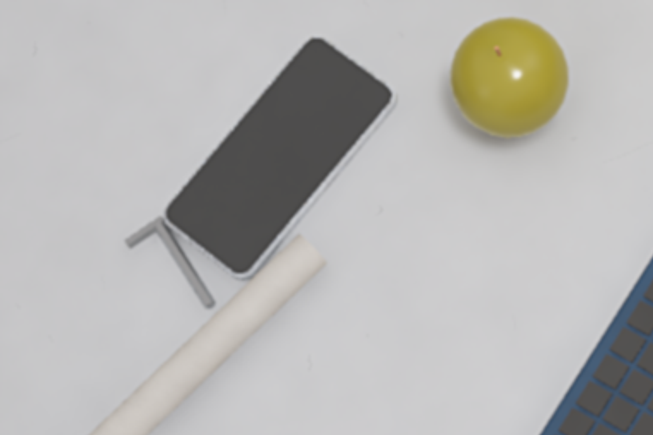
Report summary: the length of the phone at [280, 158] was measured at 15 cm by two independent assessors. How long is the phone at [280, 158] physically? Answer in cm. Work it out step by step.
True size = 15.0 cm (your figure)
No estimate is needed, so the answer is 15.0 cm.
